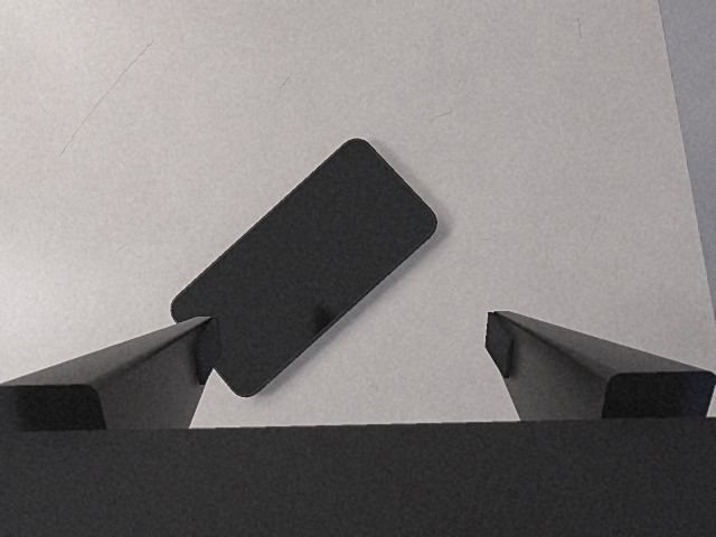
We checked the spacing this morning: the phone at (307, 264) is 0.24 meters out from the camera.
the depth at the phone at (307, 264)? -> 0.24 meters
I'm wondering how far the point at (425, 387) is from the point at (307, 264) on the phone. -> 0.096 meters
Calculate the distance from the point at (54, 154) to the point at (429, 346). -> 0.258 meters
